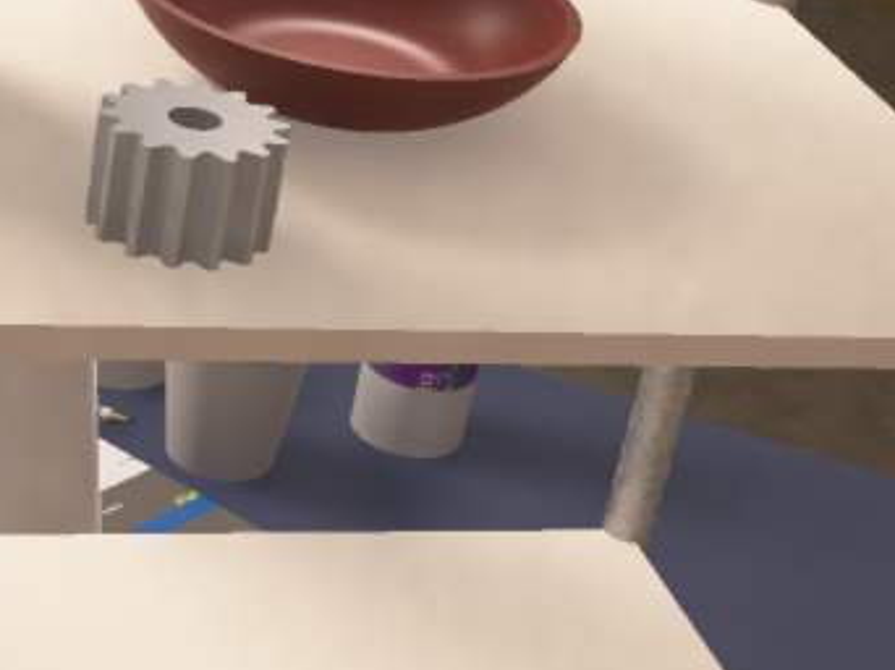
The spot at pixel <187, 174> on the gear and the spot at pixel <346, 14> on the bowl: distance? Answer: 132 mm.
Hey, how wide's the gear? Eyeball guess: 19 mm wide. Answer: 34 mm.
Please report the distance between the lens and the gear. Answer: 475 mm.
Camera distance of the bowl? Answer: 592 mm.
